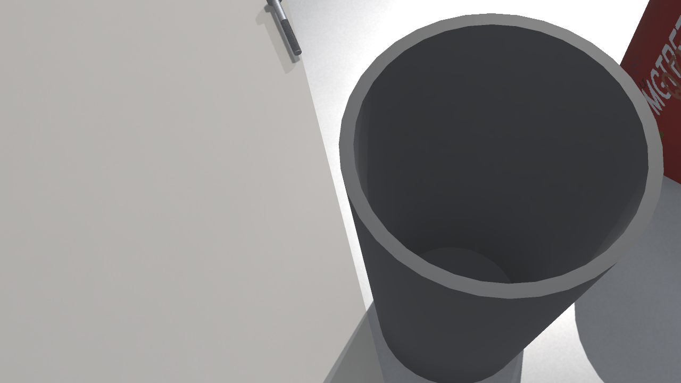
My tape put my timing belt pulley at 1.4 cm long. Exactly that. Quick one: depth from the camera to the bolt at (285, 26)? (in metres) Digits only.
0.327
